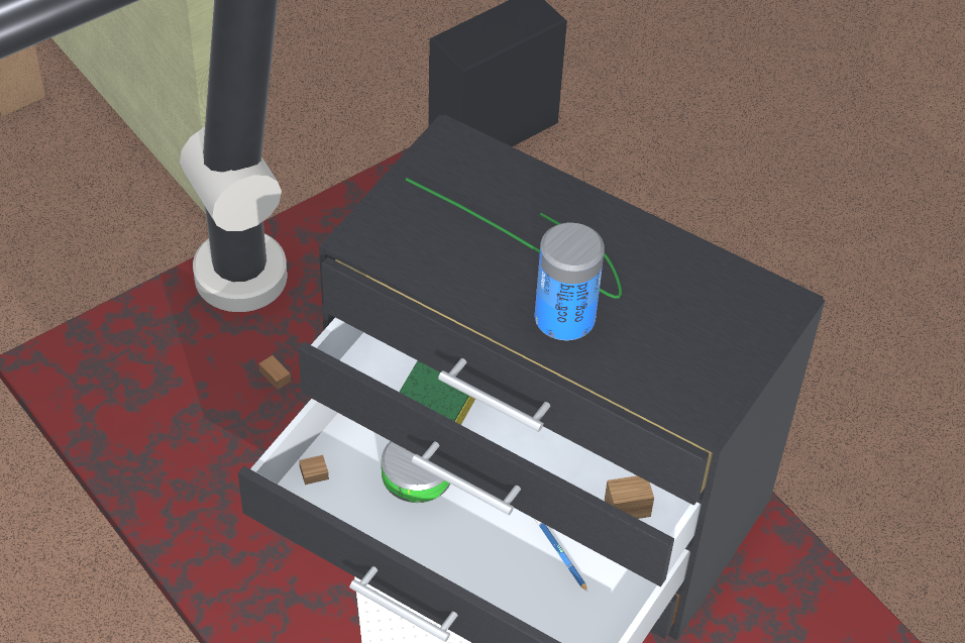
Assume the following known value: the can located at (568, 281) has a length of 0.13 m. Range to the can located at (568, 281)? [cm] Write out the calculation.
Real span = 13.0 cm (from the question)
Endpoints: (563, 340), (574, 223)
Apparent span = sqrt((574 - 563)**2 + (340 - 223)**2) = 118 px
Focal length ~ 1940 px
Depth = focal length * real span / apparent span = 1940 * 13.0 / 118 = 213.7 cm
